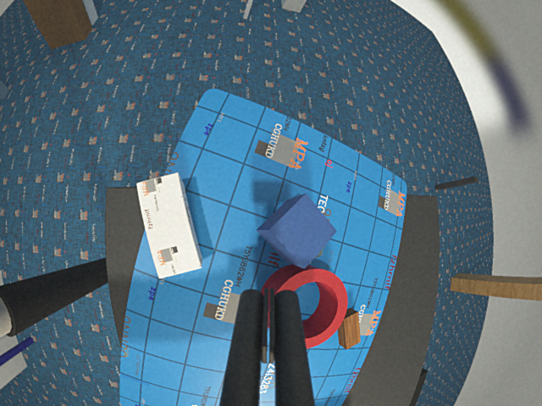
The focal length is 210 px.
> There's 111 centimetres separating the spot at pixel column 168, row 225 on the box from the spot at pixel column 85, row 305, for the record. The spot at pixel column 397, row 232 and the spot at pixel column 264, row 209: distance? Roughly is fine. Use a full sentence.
Going straight from the spot at pixel column 397, row 232 to the spot at pixel column 264, row 209 covers 23 centimetres.
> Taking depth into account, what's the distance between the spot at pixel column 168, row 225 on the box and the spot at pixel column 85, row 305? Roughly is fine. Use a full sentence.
As the crow flies, the spot at pixel column 168, row 225 on the box to the spot at pixel column 85, row 305 is 111 centimetres.
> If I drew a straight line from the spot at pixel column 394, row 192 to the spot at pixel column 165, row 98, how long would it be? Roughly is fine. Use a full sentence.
In the real scene, the spot at pixel column 394, row 192 and the spot at pixel column 165, row 98 are separated by 112 centimetres, point to point.
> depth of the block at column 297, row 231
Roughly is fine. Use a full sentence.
In camera coordinates, the block at column 297, row 231 has a depth of 20 centimetres.
